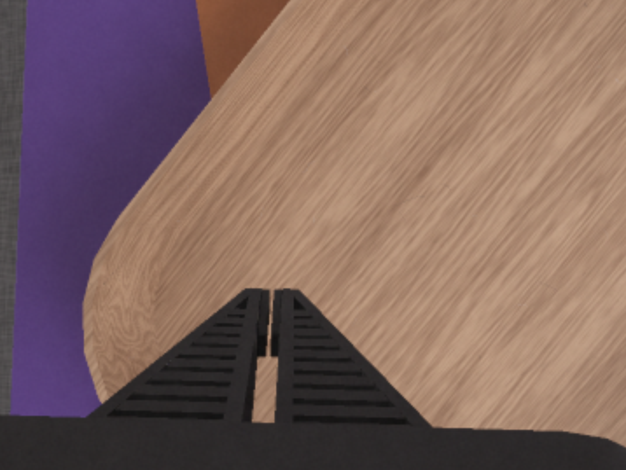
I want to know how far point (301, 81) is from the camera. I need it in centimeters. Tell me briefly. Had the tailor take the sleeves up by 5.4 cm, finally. 33.6 cm or so.
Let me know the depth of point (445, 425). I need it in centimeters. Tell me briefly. Somewhere near 31.5 cm.
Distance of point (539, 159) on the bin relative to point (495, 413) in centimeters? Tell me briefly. Just about 11.3 cm.
